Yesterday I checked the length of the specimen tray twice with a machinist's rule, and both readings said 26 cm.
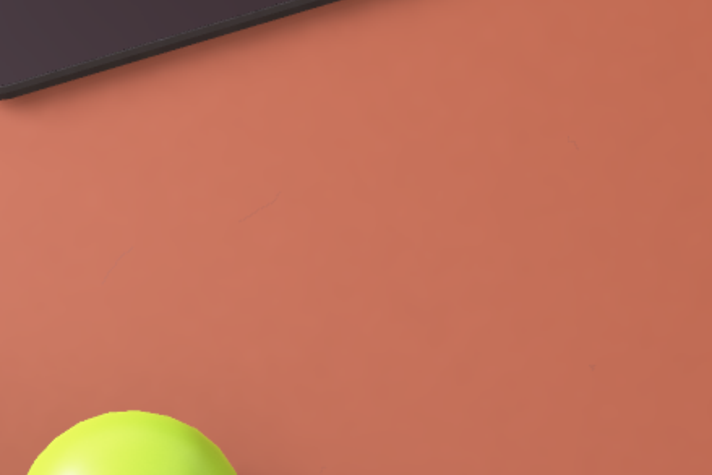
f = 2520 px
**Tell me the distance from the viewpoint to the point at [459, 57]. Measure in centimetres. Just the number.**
81.5

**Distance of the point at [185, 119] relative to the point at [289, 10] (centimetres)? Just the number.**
4.9

